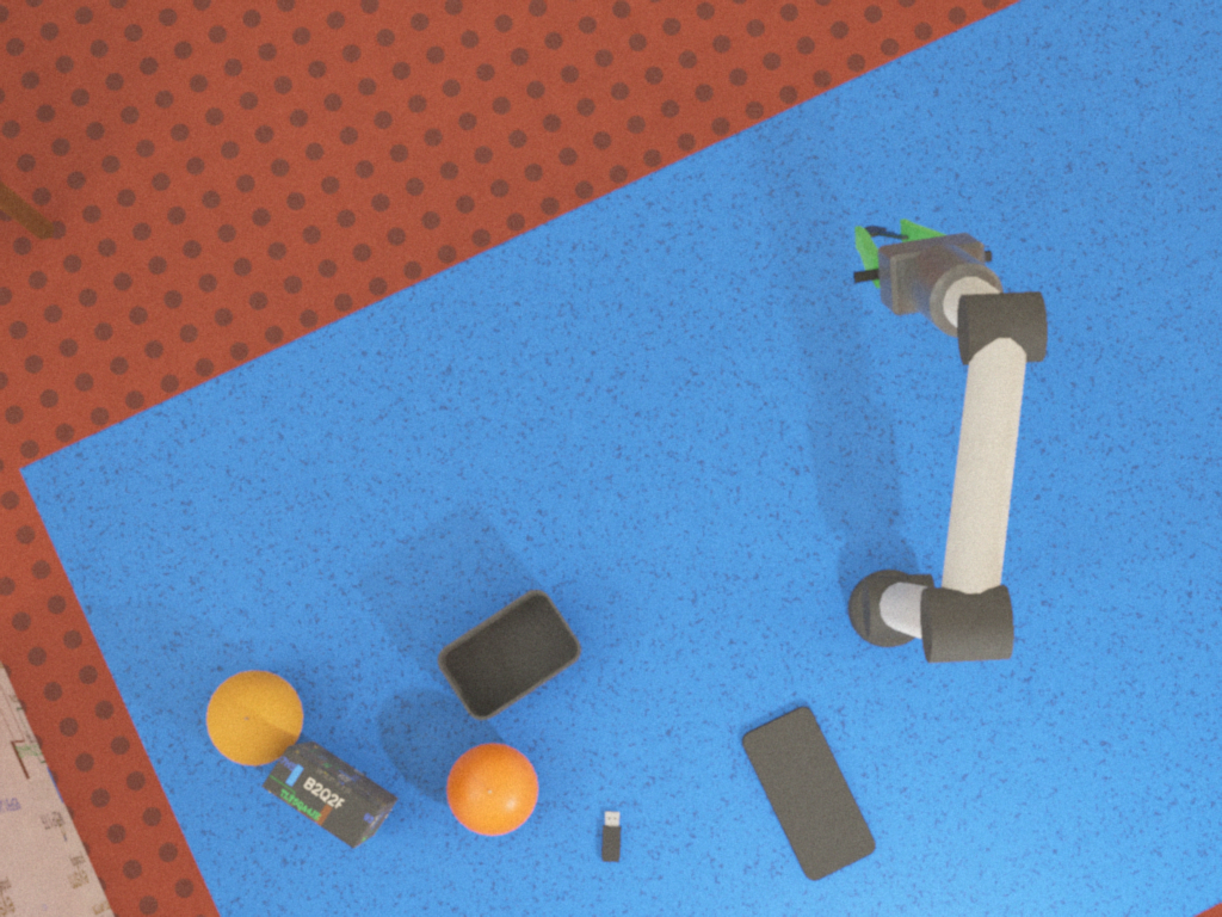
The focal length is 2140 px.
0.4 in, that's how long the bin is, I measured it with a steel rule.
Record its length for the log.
It looks closer to 0.4 ft, so I'd double-check that 0.4 in.
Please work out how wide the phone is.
about 0.2 ft
